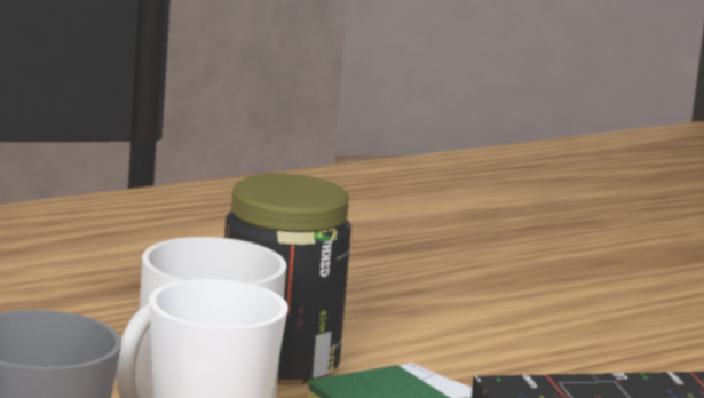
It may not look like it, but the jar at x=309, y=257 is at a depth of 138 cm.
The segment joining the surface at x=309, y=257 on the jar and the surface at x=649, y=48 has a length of 341 cm.
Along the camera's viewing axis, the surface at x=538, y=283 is 161 cm out.
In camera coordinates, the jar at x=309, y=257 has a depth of 138 cm.
